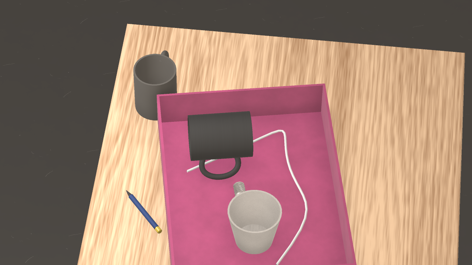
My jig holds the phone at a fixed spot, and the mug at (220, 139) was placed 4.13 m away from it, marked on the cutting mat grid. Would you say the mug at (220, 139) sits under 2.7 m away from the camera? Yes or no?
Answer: No.
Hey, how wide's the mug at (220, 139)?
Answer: 0.15 m.
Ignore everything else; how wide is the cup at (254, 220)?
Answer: 0.12 m.
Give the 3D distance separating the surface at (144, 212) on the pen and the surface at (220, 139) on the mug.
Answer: 0.25 m.
